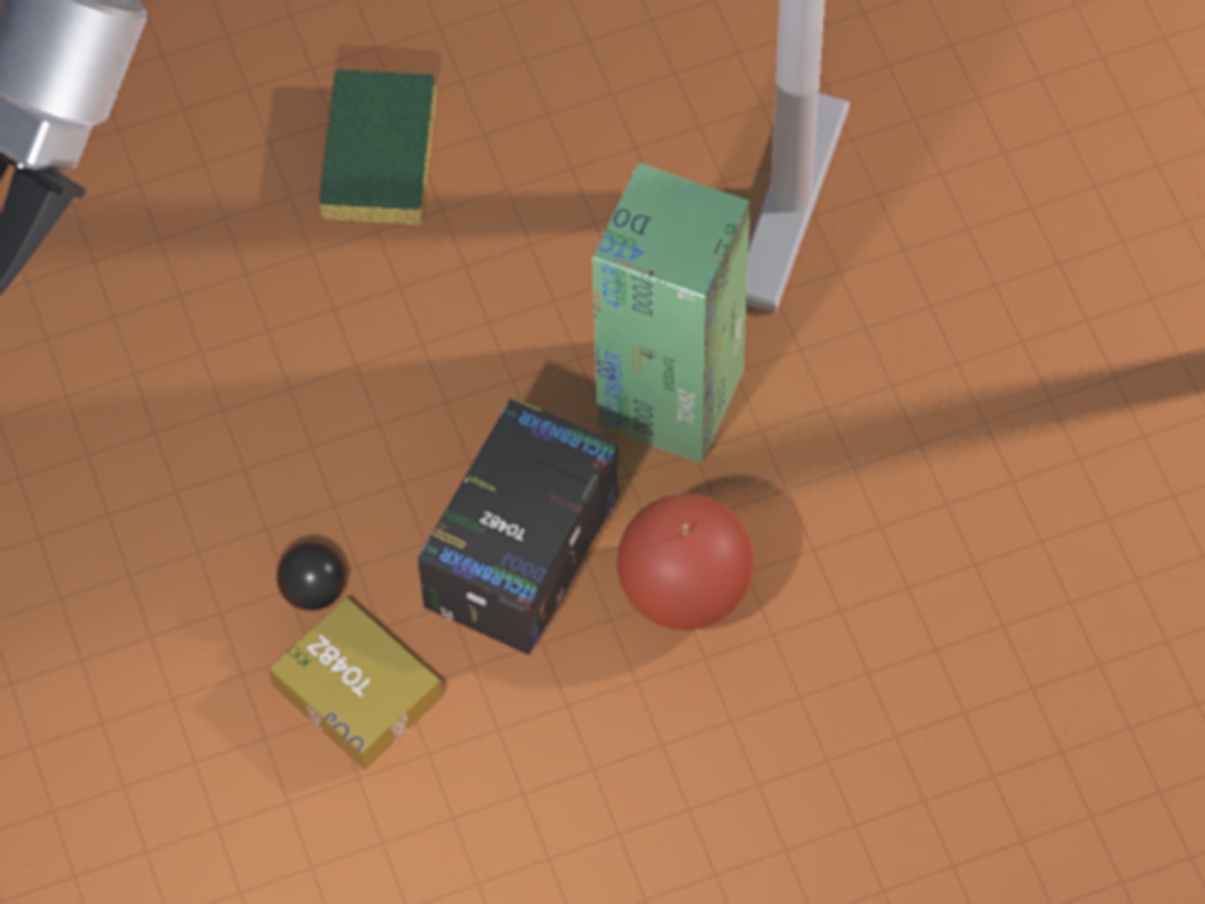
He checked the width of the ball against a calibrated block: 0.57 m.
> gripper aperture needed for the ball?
I think there's been a mix-up: it looks like 0.04 m, not 0.57 m.
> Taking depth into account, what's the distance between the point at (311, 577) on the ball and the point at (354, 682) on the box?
0.07 m.
